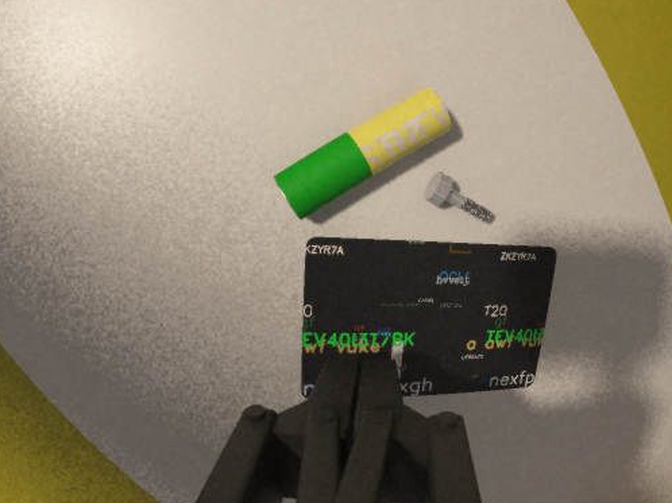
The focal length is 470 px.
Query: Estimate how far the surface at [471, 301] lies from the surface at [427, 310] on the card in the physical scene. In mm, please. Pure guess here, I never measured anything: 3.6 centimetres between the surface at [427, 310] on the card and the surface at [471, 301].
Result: 16 mm
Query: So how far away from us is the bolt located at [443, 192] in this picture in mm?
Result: 130 mm
